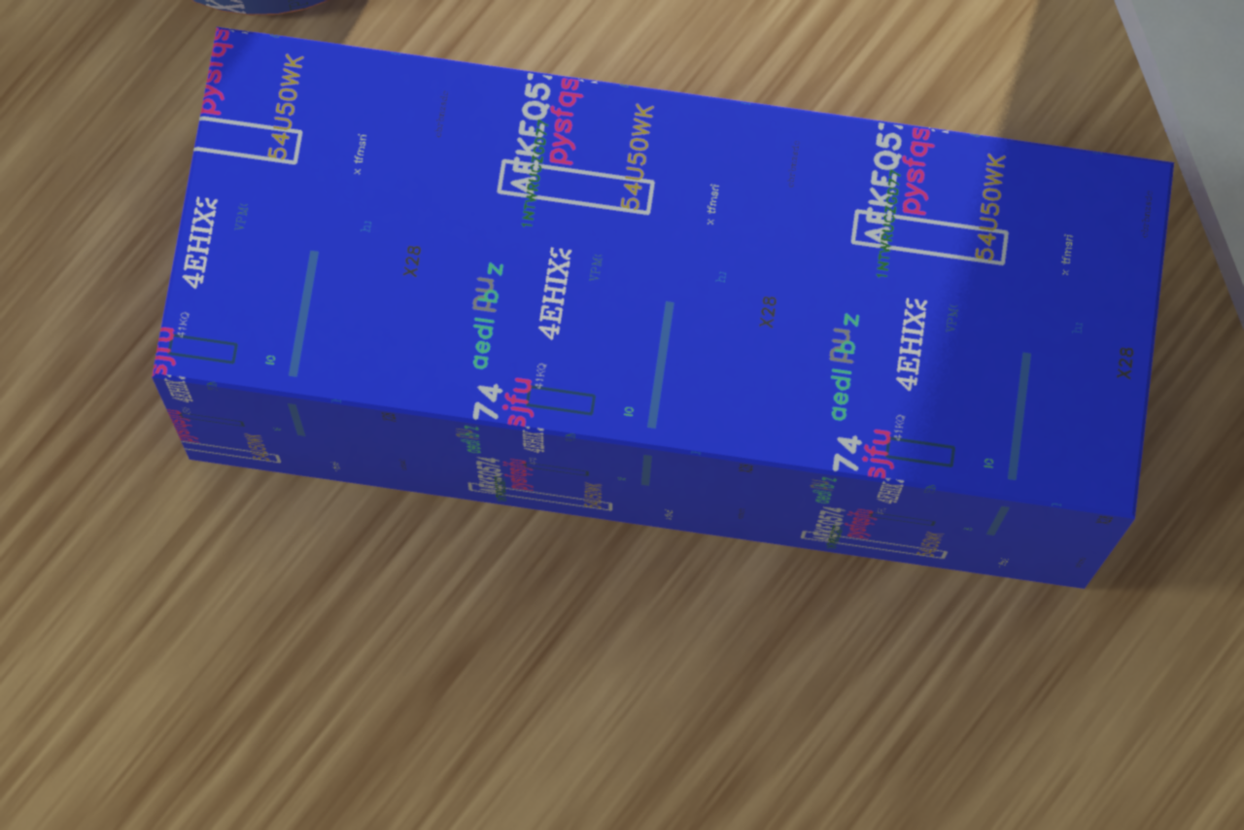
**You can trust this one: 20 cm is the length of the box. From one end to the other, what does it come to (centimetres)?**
20

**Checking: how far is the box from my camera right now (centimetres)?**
70

